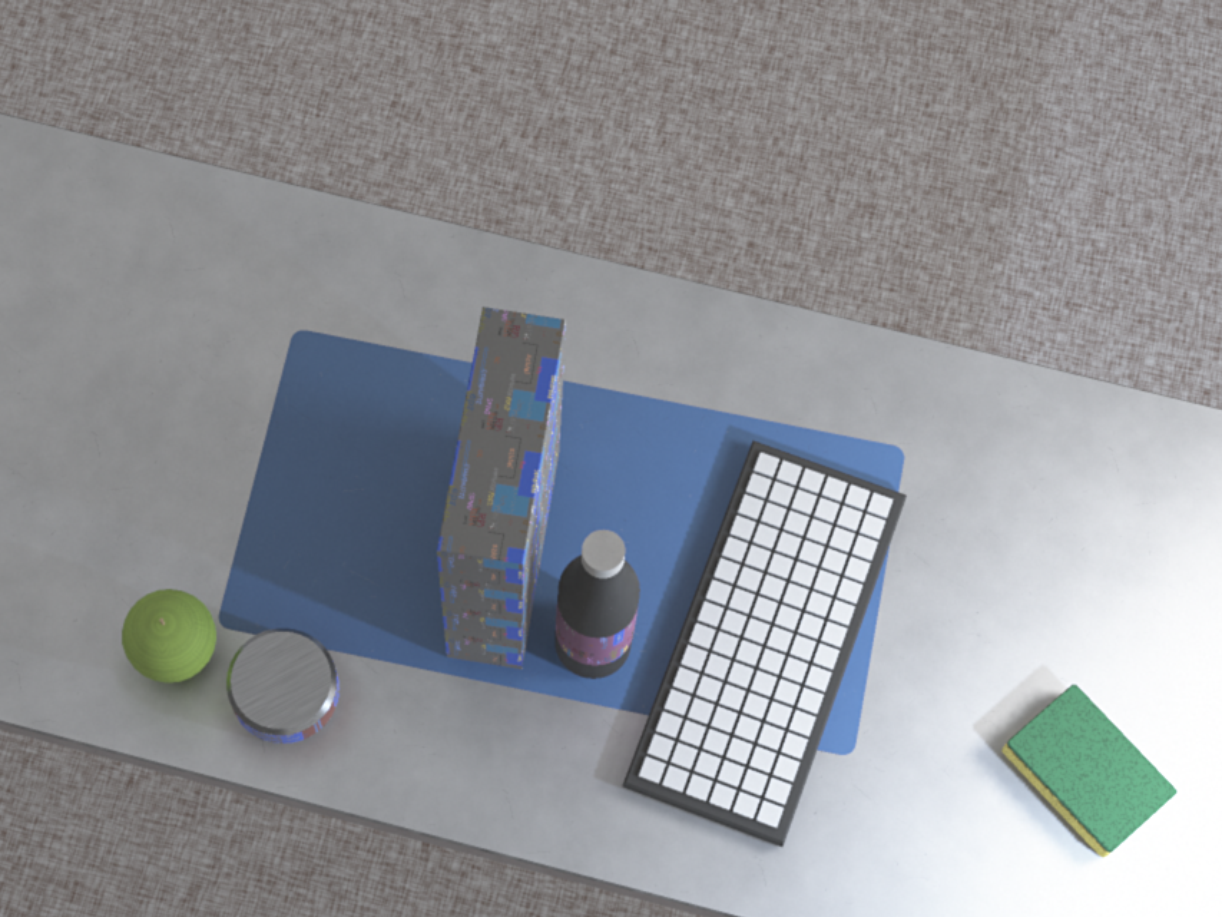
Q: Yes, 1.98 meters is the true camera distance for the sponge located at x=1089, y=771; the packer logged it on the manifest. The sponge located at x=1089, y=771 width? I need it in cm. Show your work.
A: Depth = 198.0 cm (given)
Endpoints: (1053, 804), (1125, 736)
Size in pixels = √((1125 - 1053)² + (804 - 736)²) = 99 px
Focal length ≈ 2420 px
Real size = depth × size in pixels / focal length = 198.0 × 99 / 2420 = 8.1 cm
